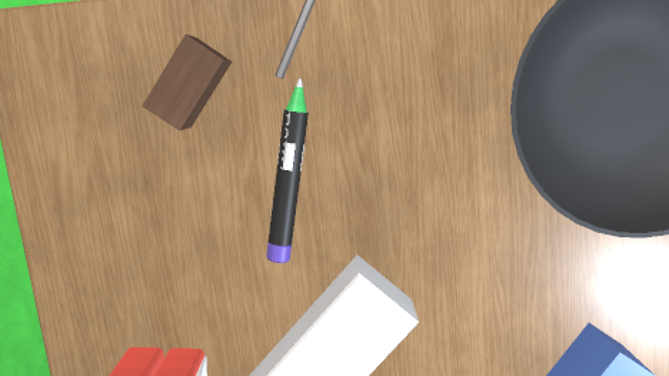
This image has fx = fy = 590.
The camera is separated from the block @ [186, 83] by 34.3 centimetres.
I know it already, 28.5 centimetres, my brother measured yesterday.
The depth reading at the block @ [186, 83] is 28.5 centimetres.
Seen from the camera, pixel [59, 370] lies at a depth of 33.7 centimetres.
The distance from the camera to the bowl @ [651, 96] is 30.3 centimetres.
